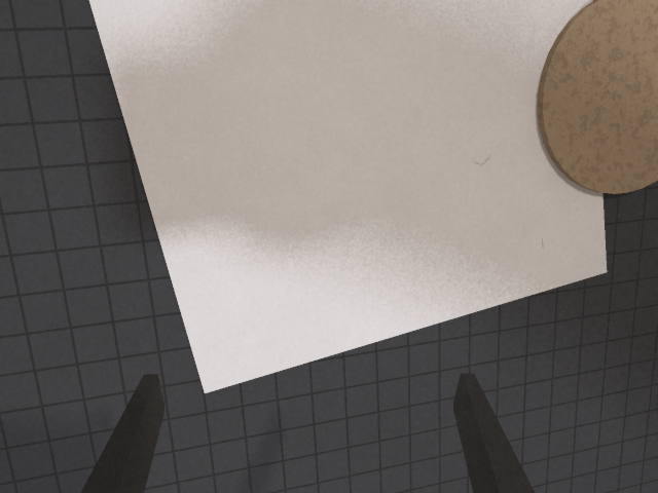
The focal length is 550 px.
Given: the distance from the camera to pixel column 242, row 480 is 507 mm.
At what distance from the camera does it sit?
507 mm

